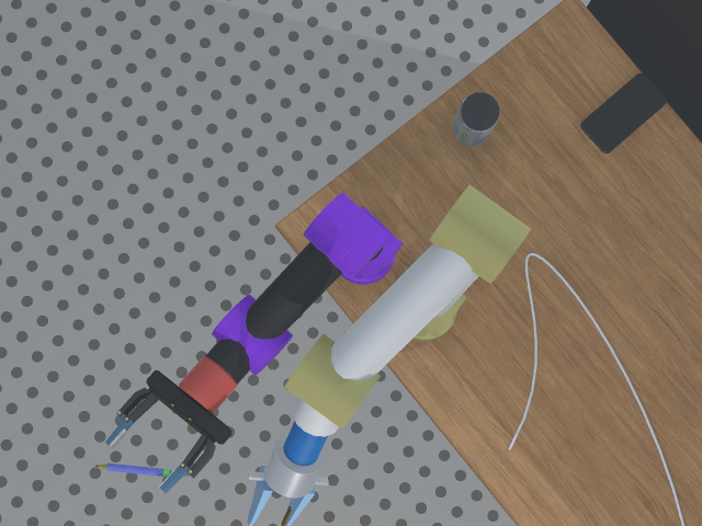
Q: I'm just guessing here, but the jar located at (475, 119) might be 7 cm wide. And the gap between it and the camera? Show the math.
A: True size ≈ 6.2 cm
Endpoints: (459, 111), (493, 128)
Size in pixels = sqrt((493 - 459)^2 + (128 - 111)^2) = 38 px
Focal length ≈ 1470 px
Distance = focal length * true size / size in pixels = 1470 * 6.2 / 38 = 239.8 cm
